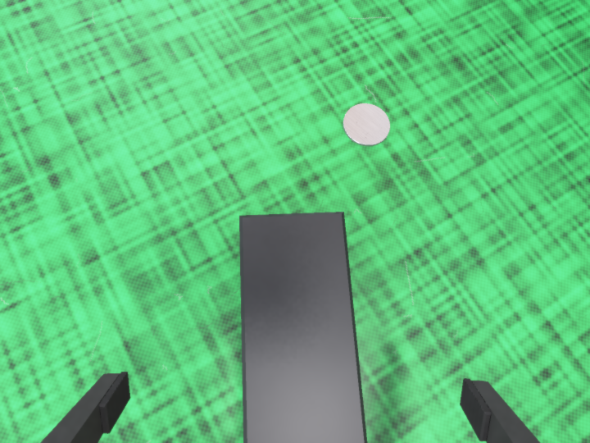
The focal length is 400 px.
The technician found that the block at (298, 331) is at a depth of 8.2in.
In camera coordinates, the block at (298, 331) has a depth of 8.2in.
